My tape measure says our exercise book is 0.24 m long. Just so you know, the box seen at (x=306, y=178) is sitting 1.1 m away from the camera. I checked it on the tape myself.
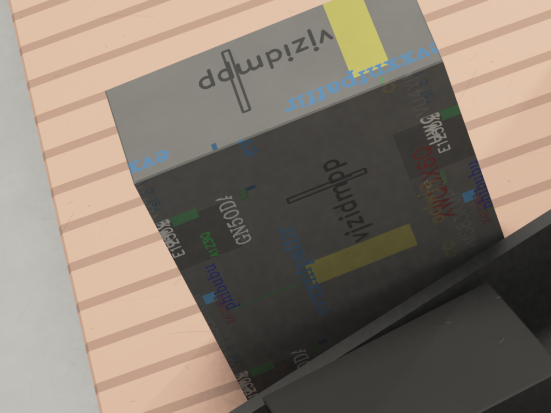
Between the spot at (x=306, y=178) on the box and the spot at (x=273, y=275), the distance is 0.06 m.
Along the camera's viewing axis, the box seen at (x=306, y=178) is 1.1 m out.
